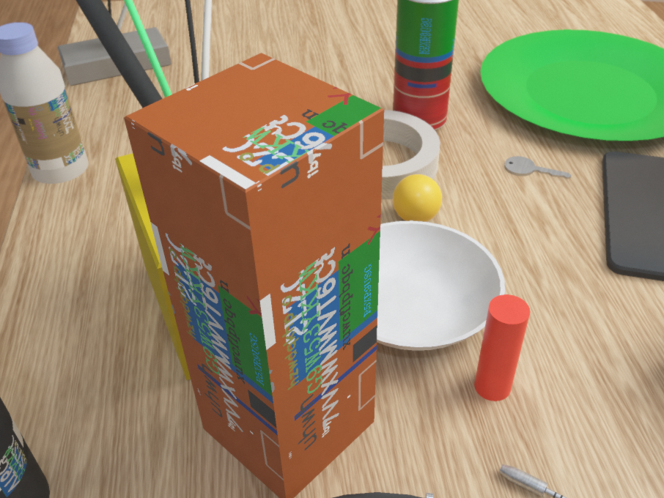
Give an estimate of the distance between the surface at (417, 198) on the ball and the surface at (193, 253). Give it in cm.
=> 27.7cm.
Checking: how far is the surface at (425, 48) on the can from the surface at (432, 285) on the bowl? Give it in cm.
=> 22.4cm.
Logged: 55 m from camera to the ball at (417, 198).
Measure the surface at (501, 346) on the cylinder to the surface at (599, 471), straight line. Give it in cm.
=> 9.3cm.
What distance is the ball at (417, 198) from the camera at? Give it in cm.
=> Roughly 55.1cm. The 55 m figure must have the wrong number or unit.
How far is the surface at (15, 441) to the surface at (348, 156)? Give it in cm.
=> 23.1cm.
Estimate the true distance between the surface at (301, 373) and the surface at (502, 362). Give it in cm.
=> 14.2cm.
